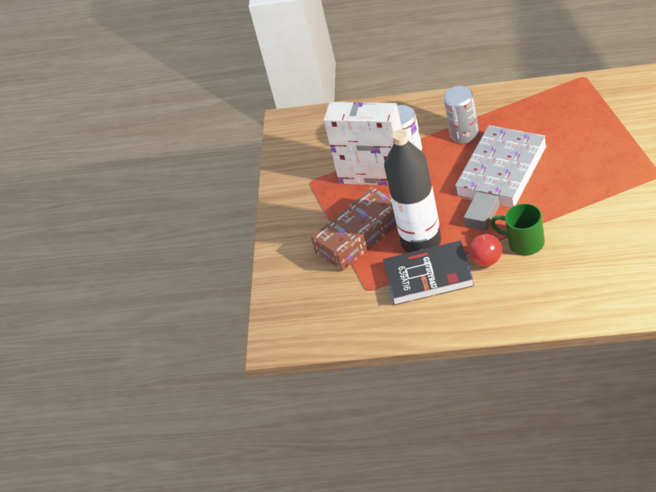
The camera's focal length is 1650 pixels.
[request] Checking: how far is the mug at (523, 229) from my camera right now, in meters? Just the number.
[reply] 3.4
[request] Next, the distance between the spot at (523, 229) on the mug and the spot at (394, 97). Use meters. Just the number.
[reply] 0.61
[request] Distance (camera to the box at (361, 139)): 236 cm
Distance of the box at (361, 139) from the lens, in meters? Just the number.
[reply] 2.36
